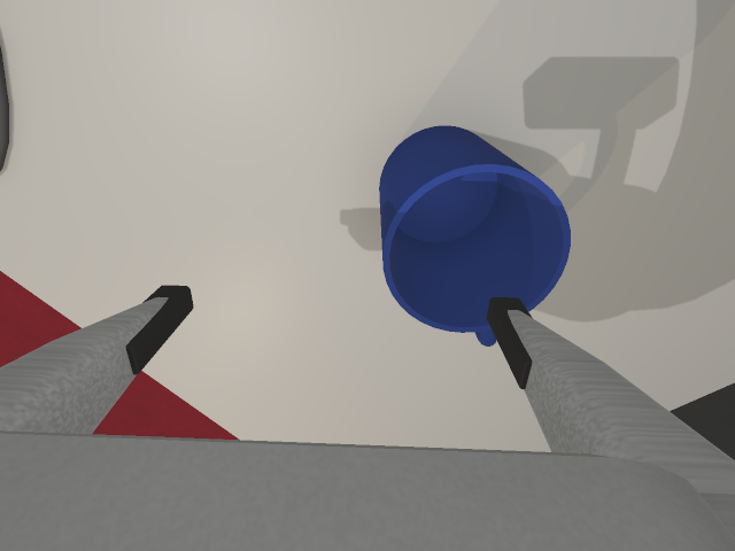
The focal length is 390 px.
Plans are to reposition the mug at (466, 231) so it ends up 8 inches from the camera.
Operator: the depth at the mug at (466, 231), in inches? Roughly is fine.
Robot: 10 inches
